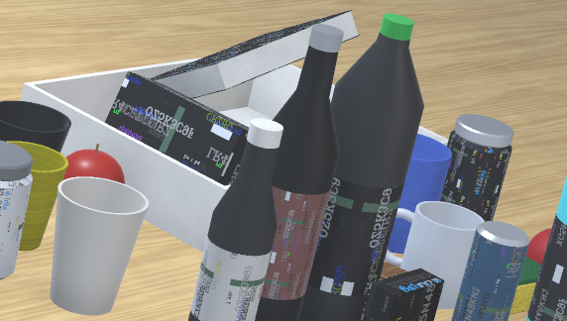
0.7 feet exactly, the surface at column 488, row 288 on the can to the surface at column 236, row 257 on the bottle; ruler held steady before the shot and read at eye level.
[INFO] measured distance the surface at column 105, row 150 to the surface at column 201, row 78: 0.4 feet
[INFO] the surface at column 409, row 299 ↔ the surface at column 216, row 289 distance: 0.6 feet
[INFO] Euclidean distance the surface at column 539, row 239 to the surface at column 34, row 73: 1.7 feet
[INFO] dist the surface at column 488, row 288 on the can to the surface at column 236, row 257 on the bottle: 0.7 feet
